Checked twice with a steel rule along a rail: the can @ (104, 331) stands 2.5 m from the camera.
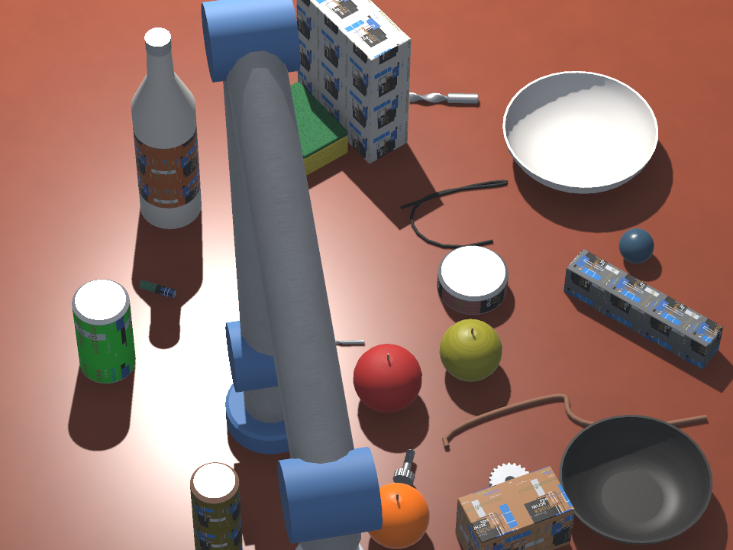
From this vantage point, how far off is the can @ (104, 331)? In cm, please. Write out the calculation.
Depth ≈ 250.0 cm (from the question)
Answer: 250.0 cm
